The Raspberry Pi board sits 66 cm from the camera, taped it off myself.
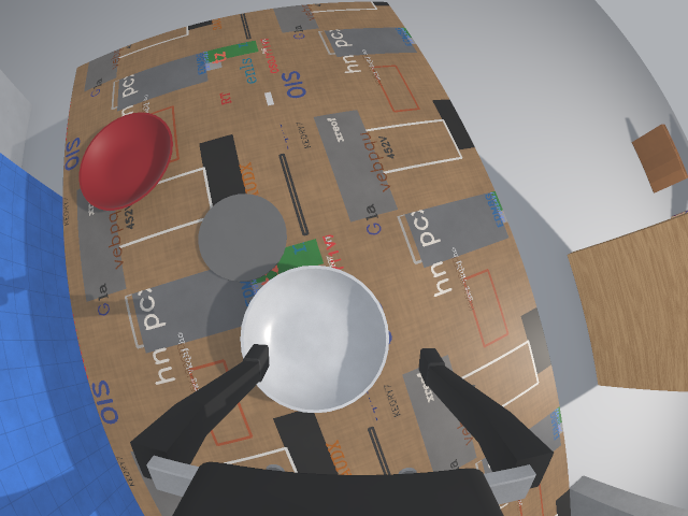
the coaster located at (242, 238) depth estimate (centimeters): 32.2
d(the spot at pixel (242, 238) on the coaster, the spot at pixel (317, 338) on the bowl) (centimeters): 12.8
